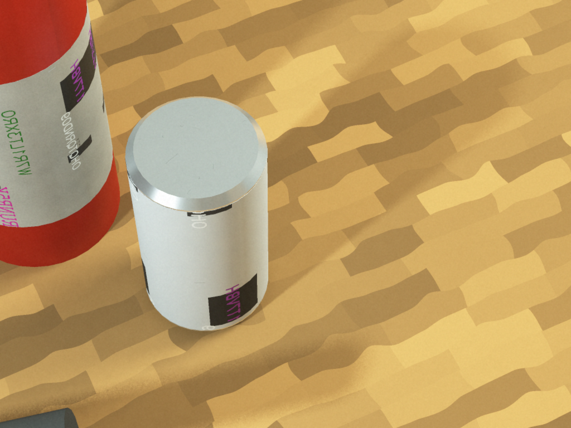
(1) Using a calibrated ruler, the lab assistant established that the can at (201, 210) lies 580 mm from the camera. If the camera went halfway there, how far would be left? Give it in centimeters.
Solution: 29cm
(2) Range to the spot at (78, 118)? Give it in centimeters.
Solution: Approx. 62.2cm
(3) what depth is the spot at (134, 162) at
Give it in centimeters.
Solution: Approx. 59cm
